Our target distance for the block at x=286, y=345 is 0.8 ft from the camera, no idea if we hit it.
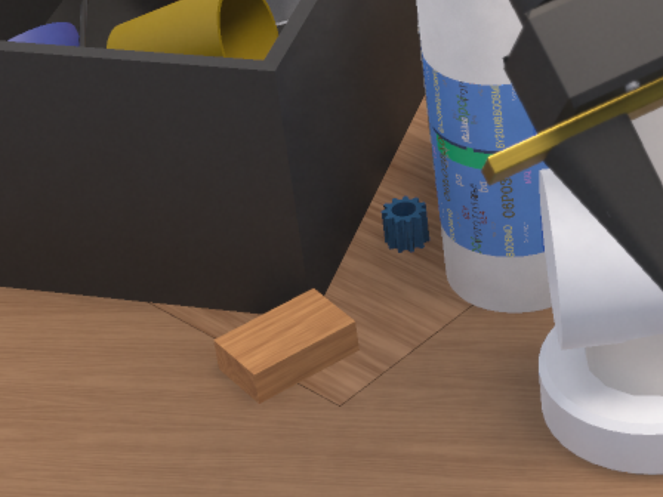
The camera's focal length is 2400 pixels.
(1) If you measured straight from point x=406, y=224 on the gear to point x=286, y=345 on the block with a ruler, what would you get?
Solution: 0.4 ft
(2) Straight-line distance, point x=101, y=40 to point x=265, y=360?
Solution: 1.3 ft
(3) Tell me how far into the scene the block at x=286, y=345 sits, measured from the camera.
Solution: 4.4 ft
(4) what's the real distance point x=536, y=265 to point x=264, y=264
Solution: 0.5 ft
